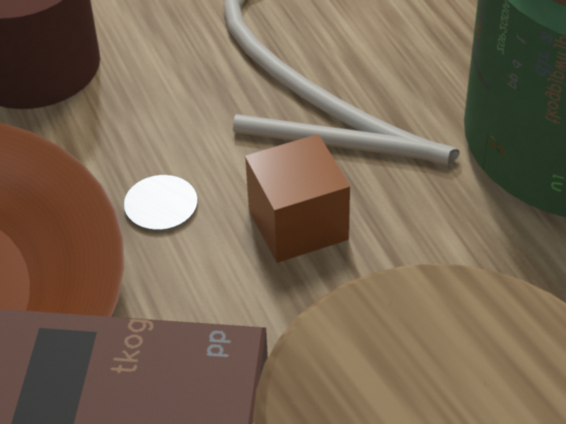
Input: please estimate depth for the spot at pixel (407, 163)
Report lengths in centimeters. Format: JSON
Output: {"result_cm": 42.5}
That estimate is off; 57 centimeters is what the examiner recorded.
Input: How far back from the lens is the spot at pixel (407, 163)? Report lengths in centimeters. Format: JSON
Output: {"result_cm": 57}
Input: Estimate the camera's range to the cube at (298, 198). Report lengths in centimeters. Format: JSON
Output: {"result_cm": 51.1}
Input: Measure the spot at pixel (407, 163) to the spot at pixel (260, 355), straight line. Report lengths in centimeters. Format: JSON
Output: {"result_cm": 24.1}
